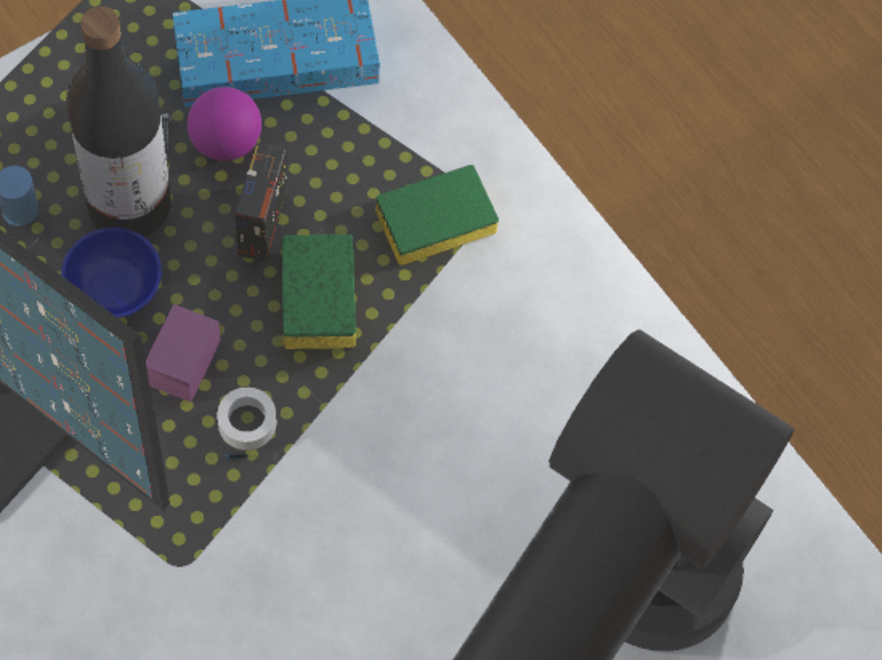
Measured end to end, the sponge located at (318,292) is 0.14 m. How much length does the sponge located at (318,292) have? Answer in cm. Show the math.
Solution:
Actual span = 14.0 cm (your figure)
So the length is 14.0 cm.
